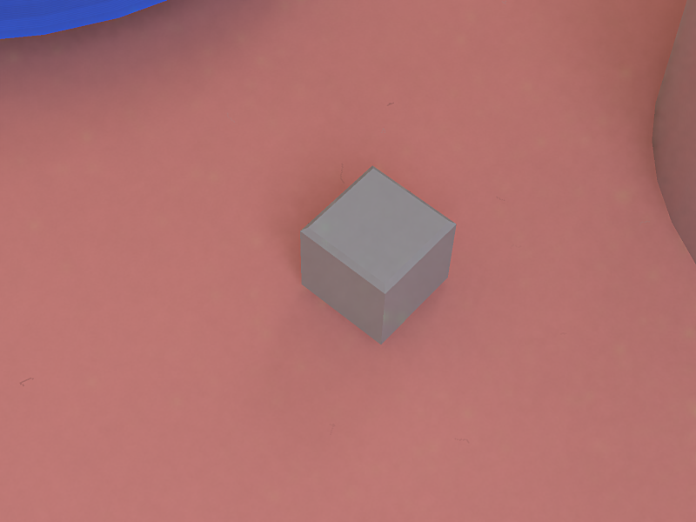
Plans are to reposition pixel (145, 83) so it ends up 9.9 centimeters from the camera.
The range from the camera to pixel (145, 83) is 35.7 centimeters.
